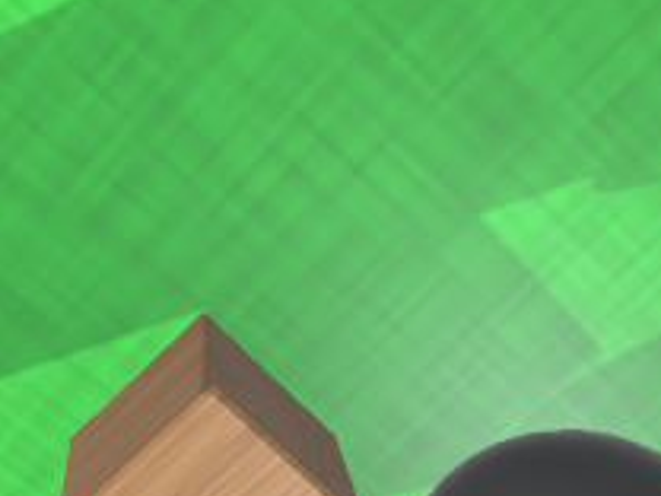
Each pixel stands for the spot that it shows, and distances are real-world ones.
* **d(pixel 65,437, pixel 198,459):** 5 cm
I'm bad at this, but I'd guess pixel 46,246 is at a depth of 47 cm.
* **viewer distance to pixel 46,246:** 22 cm
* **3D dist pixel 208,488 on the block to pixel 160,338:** 4 cm
